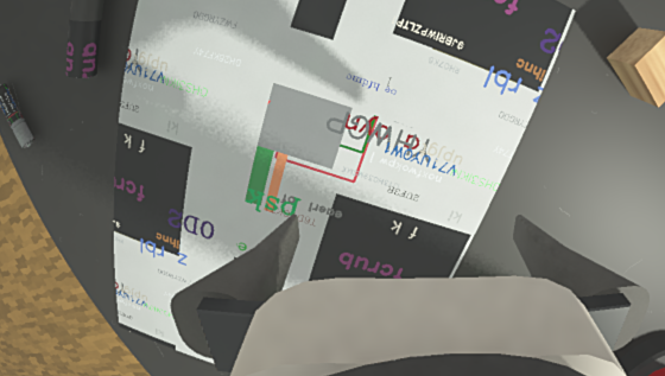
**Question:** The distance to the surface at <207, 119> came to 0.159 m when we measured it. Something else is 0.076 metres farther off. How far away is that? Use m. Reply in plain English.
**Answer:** It works out to 0.235 metres.

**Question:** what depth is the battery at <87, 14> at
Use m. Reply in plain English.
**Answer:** The depth is 0.133 metres.

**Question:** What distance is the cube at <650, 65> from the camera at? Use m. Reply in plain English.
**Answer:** 0.11 metres from the camera.

